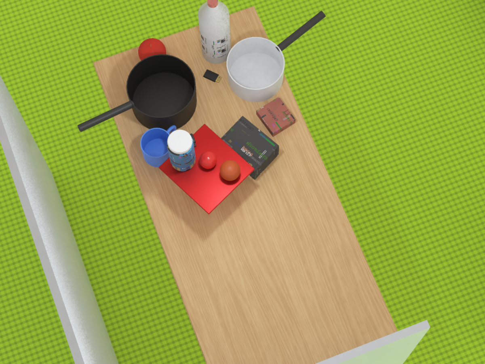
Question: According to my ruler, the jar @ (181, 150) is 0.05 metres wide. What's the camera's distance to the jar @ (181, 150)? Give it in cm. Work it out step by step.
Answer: Physical span = 5.0 cm, as given
Edges: (168, 152), (193, 147)
Span in the image = √((193 - 168)² + (152 - 147)²) = 25 px
Focal length ≈ 1070 px
Depth = focal length × physical span / span in the image = 1070 × 5.0 / 25 = 214.0 cm
